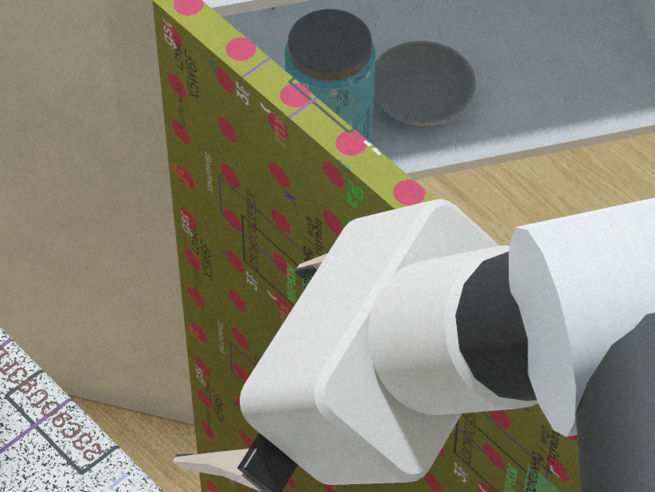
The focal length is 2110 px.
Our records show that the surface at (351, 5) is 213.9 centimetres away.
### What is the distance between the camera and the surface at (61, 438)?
That's 111.6 centimetres.

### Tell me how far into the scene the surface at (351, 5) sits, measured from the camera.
213.9 centimetres from the camera.

